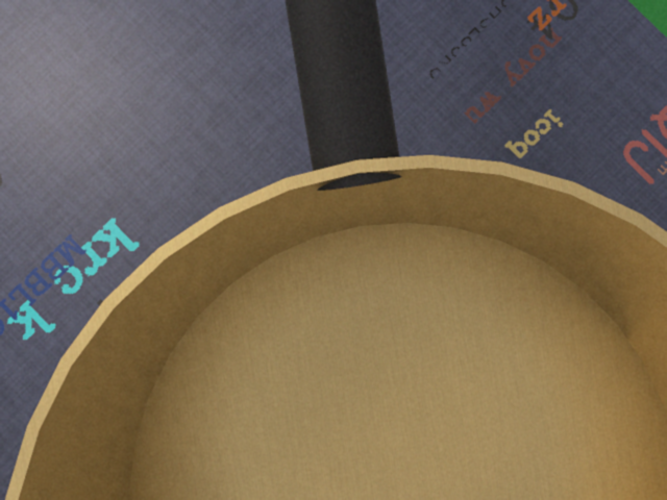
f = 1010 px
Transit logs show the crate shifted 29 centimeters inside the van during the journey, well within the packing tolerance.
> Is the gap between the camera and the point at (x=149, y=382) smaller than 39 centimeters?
Yep
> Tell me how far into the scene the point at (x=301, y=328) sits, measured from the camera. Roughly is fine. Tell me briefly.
The point at (x=301, y=328) has a depth from the camera of 35 centimeters.
